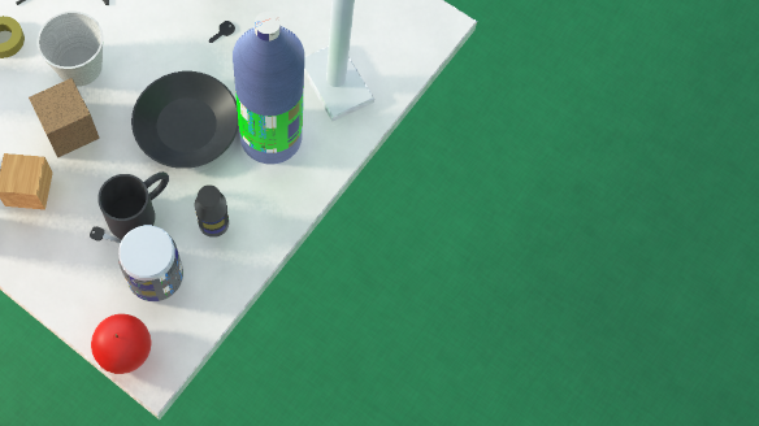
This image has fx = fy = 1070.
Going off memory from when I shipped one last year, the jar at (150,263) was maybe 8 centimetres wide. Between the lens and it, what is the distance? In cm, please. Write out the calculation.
Real size ~ 7.3 cm
Endpoints: (122, 272), (178, 254)
Apparent size = sqrt((178 - 122)**2 + (272 - 254)**2) = 59 px
Depth = focal length * real size / apparent size = 1070 * 7.3 / 59 = 132.4 cm
